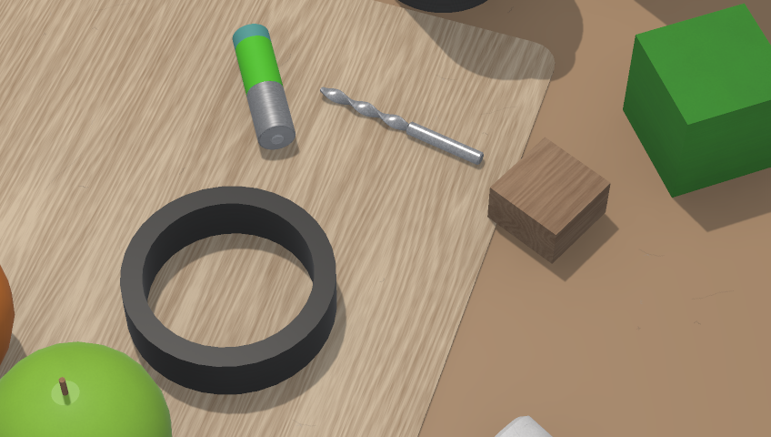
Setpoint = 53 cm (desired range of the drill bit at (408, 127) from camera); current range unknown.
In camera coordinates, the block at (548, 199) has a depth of 88 cm.
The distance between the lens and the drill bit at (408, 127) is 93 cm.
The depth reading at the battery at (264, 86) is 92 cm.
